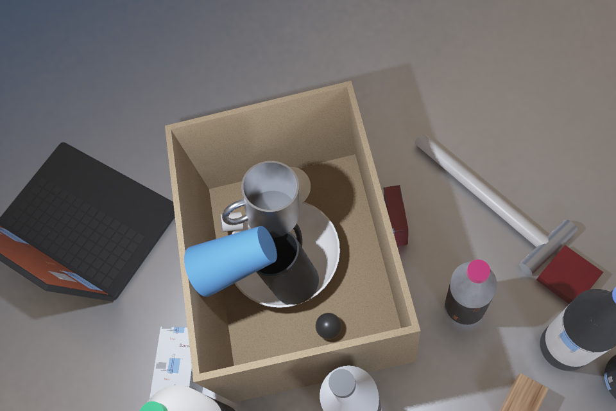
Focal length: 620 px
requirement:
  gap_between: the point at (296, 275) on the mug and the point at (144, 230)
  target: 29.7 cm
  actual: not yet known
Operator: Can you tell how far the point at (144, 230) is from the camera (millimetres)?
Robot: The depth is 1133 millimeters.
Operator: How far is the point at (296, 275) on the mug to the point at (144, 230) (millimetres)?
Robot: 351 millimeters
